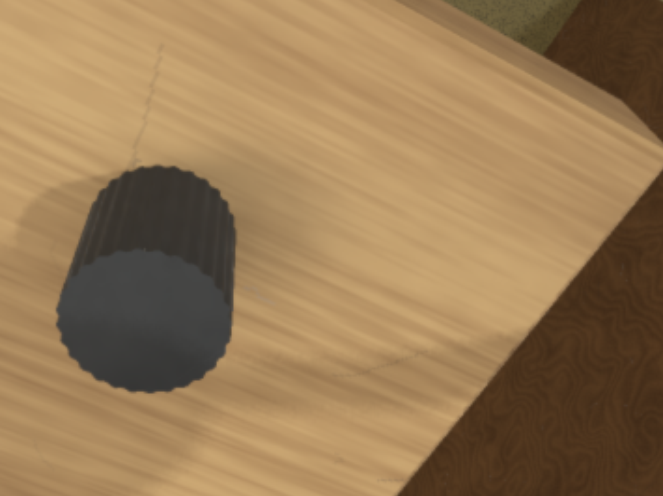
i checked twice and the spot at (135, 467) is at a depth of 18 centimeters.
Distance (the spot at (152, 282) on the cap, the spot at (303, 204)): 3.6 centimeters
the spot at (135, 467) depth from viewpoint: 18 centimeters
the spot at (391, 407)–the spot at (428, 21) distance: 7.6 centimeters
